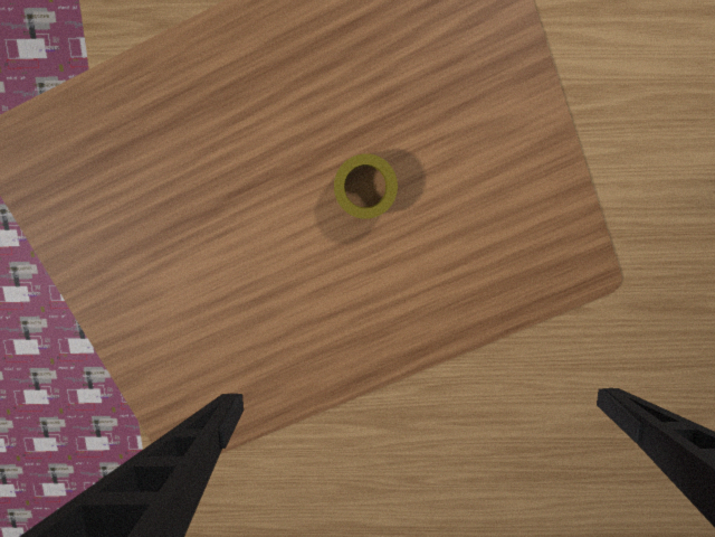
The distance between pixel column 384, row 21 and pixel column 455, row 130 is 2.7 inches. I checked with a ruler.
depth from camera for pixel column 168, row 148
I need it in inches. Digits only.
9
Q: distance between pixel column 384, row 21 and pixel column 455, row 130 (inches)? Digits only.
2.7
